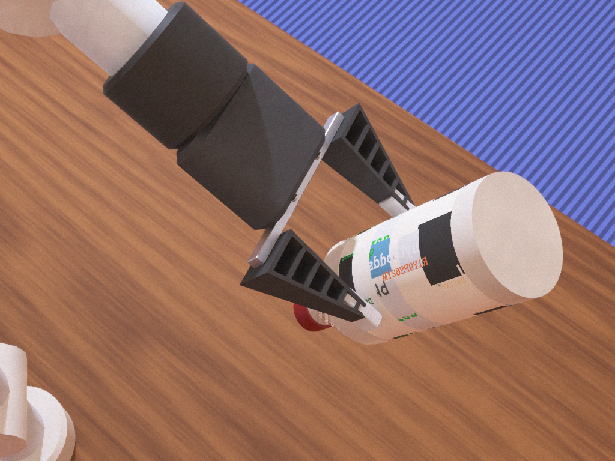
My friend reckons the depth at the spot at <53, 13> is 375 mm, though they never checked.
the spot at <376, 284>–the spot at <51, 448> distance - 321 mm
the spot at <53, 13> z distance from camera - 451 mm
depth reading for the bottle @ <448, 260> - 465 mm
